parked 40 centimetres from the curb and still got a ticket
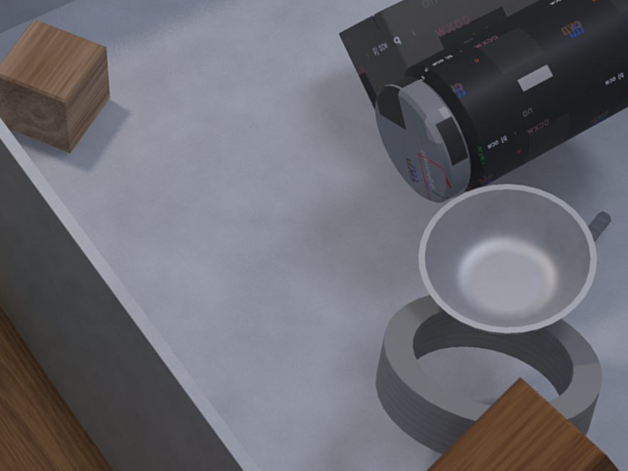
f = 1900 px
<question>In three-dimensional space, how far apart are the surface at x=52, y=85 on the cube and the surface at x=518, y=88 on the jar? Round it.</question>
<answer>25 centimetres.</answer>
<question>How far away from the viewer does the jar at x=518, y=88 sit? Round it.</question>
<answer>93 centimetres.</answer>
